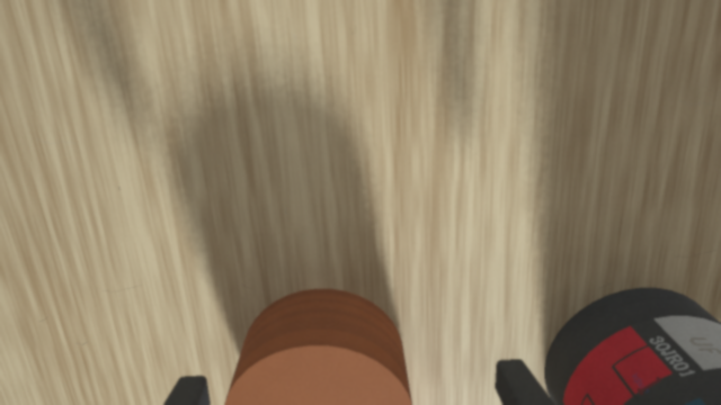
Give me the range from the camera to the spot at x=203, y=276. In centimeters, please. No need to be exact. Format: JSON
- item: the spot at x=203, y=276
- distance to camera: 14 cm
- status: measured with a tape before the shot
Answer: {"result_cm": 14}
